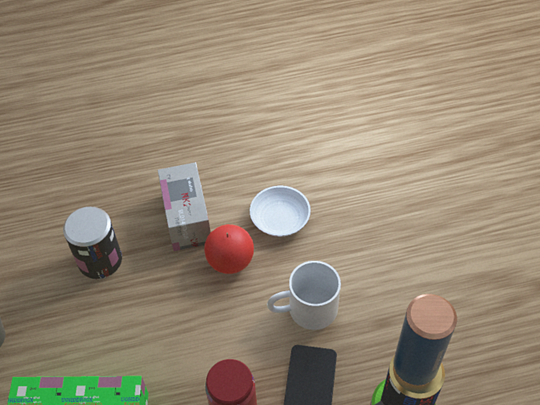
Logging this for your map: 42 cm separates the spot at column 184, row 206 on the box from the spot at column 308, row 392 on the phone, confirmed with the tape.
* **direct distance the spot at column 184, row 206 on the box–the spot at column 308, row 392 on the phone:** 42 cm
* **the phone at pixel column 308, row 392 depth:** 133.7 cm
